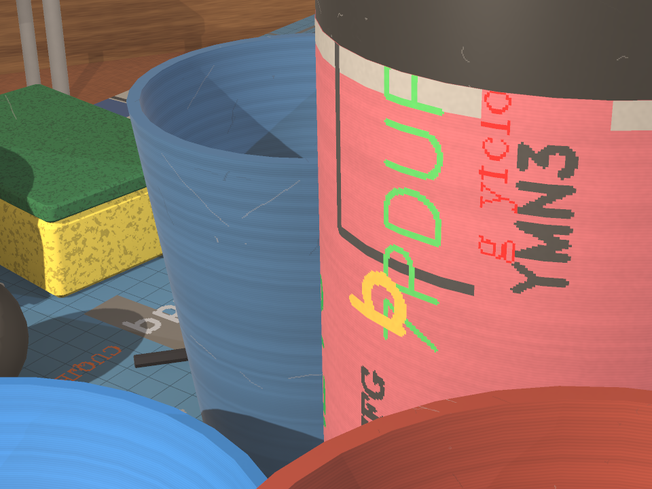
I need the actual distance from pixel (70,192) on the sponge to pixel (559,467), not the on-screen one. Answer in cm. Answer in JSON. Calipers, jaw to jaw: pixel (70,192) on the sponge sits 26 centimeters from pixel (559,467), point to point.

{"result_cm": 26}

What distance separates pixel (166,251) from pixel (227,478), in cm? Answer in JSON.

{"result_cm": 6.2}

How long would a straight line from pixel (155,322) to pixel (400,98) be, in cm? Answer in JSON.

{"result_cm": 23.9}

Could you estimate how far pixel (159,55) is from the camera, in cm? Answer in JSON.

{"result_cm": 285.9}

